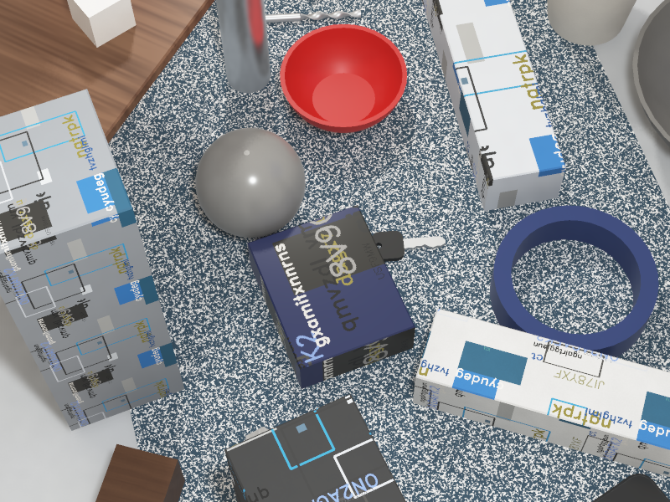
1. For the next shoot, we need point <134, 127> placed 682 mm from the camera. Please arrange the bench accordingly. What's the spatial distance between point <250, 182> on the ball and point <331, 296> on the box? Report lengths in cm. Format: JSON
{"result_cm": 8.1}
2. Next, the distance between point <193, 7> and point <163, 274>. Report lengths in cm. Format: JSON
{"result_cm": 17.4}
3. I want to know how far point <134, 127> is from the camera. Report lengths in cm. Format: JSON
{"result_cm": 84.8}
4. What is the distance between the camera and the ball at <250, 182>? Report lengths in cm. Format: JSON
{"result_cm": 75.4}
